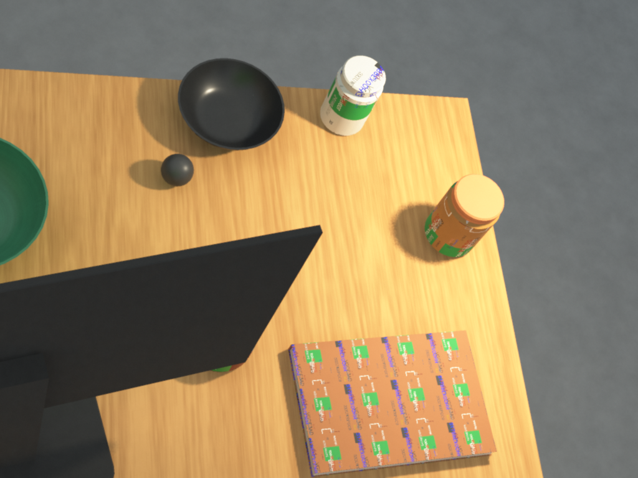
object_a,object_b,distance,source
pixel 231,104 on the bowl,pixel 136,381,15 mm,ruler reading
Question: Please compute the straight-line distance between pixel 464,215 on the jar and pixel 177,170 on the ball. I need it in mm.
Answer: 373 mm

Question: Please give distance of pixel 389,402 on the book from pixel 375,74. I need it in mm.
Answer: 437 mm

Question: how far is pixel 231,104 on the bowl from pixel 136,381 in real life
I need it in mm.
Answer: I think there's been a mix-up: it looks like 488 mm, not 15 mm.

